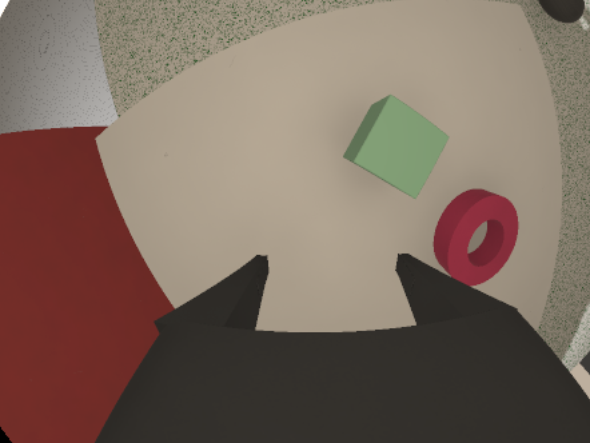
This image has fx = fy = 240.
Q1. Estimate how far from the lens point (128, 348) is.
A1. about 12.6 inches

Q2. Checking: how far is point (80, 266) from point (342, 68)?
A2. about 18.8 inches

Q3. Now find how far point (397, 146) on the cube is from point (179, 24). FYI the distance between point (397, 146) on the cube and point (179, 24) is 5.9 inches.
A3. 5.9 inches

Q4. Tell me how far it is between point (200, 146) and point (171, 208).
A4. about 1.8 inches

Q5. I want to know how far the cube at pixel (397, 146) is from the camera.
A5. about 3.5 inches

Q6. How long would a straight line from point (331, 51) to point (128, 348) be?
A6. about 20.9 inches

